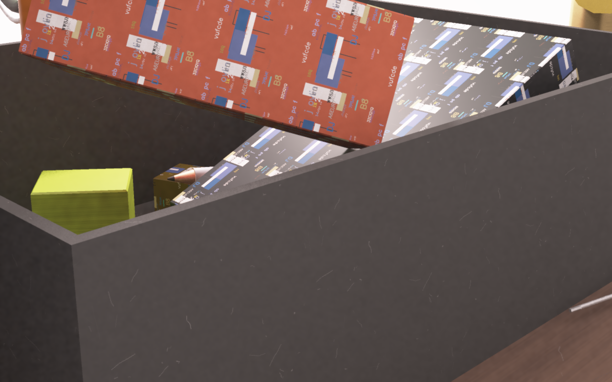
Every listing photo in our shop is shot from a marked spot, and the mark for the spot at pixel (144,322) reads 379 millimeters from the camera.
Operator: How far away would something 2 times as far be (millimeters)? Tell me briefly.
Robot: It works out to 758 millimeters.
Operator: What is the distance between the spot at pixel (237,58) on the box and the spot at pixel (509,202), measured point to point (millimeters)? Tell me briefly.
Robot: I get 193 millimeters.
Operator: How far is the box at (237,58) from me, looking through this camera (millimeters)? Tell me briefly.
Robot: The camera is 527 millimeters from the box at (237,58).
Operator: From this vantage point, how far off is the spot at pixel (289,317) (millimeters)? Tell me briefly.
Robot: It's 445 millimeters away.
